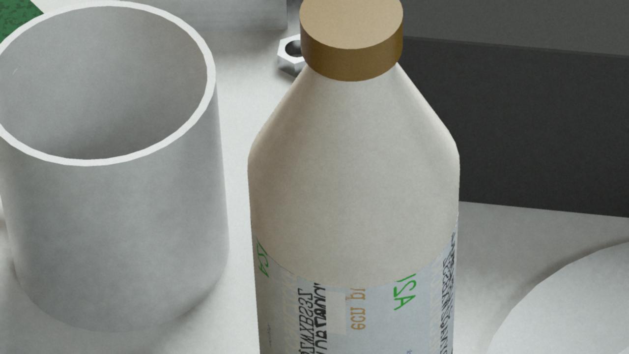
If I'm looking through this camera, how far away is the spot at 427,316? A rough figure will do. I'd say 66 cm.
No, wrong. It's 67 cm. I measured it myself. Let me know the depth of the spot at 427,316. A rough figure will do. The depth is 67 cm.
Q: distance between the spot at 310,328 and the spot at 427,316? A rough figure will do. Straight line: 4 cm.
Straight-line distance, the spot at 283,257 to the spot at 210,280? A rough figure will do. 16 cm
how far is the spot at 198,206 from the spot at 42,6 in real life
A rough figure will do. Straight line: 20 cm.
